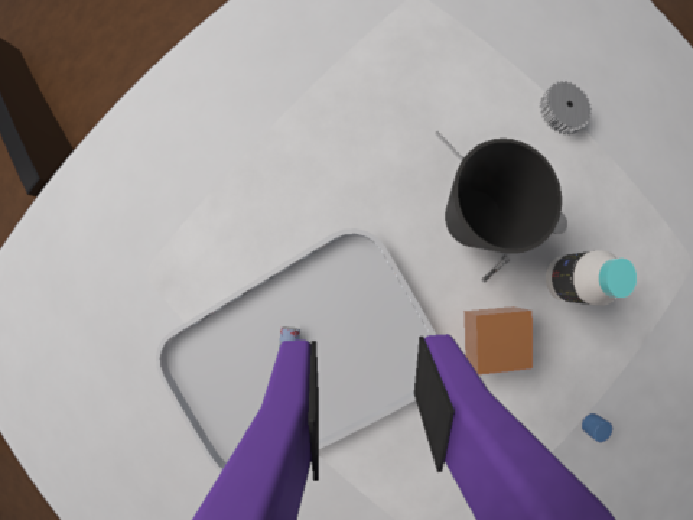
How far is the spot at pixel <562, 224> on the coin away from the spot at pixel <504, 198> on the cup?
I get 0.075 m.
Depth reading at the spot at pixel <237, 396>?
About 0.386 m.
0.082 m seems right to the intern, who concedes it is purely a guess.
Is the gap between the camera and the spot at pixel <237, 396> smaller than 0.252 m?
nope
